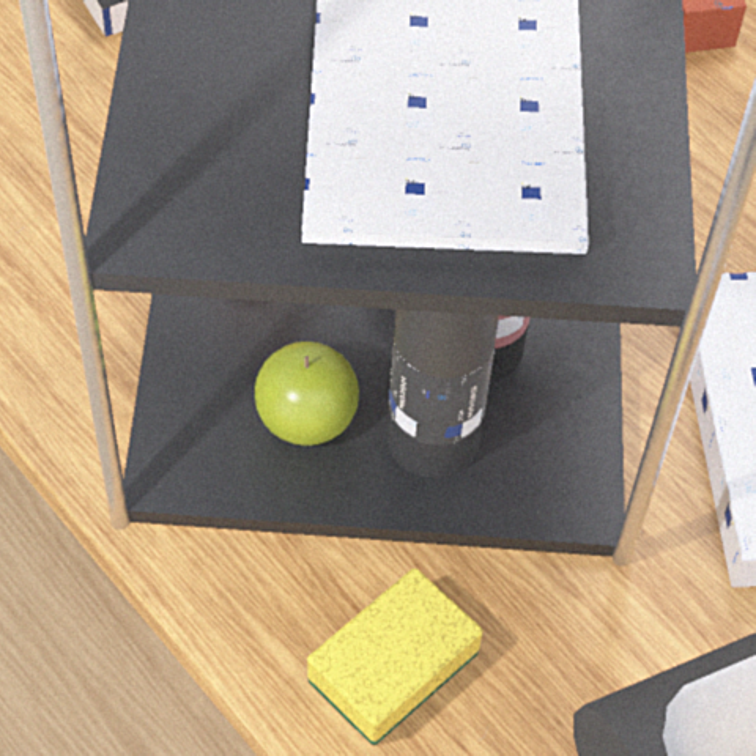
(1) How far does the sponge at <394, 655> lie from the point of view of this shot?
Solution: 108.6 centimetres
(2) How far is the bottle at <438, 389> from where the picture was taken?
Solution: 108.9 centimetres
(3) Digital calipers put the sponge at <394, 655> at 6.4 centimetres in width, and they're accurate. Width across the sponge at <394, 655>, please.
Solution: 6.4 centimetres
